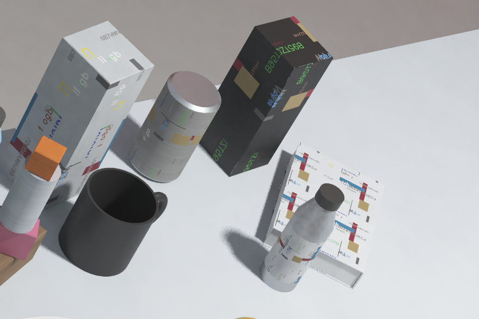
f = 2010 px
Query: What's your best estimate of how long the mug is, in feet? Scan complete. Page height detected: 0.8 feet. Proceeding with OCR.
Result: Maybe 0.4 feet.
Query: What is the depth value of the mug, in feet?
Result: About 6.9 feet from the camera.
